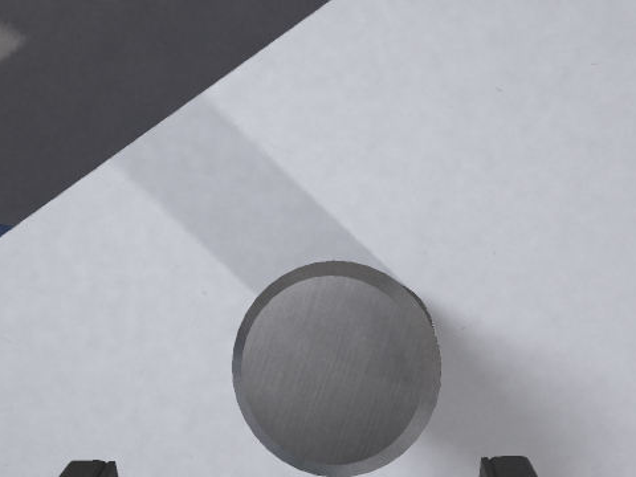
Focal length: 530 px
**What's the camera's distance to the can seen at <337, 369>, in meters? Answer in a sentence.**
I'd estimate 0.129 m.

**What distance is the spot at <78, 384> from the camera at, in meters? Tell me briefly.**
About 0.289 m.

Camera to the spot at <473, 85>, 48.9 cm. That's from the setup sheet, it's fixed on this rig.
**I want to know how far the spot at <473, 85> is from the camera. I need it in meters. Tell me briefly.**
Depth: 0.489 m.

